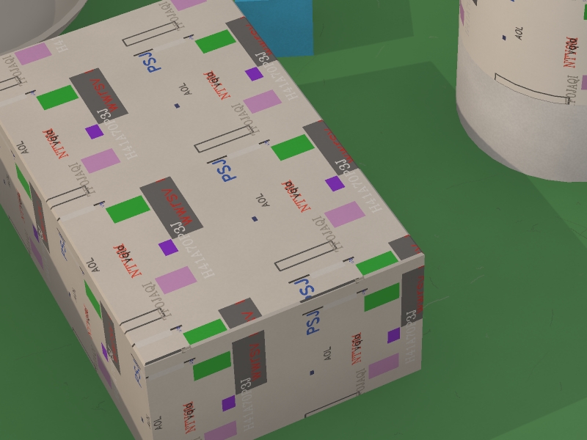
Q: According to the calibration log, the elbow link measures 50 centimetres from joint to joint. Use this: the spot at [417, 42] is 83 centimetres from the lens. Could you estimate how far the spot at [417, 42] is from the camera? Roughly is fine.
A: 83 centimetres
